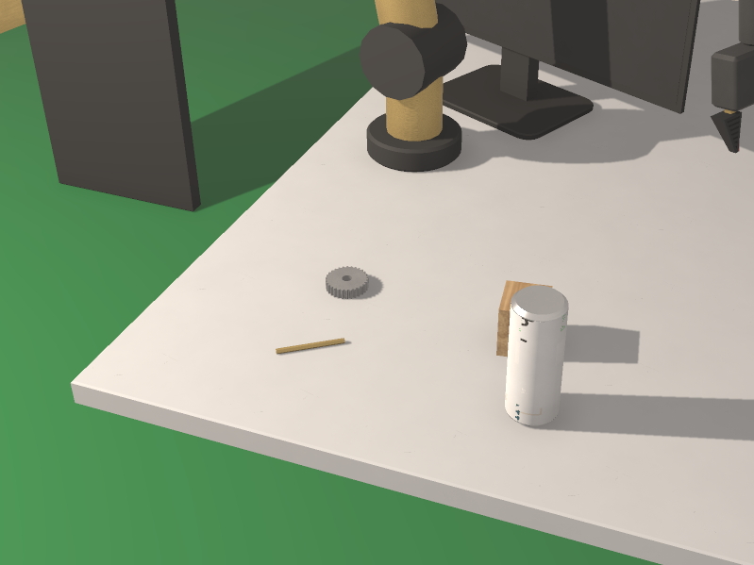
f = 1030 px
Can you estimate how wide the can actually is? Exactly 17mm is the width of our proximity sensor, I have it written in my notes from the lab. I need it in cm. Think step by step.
Distance ~ 94.9 cm
Edge pixels: (508, 353), (563, 357)
Size in the image = sqrt((563 - 508)**2 + (357 - 353)**2) = 55 px
Real size = distance * size in the image / focal length = 94.9 * 55 / 1030 = 5.1 cm
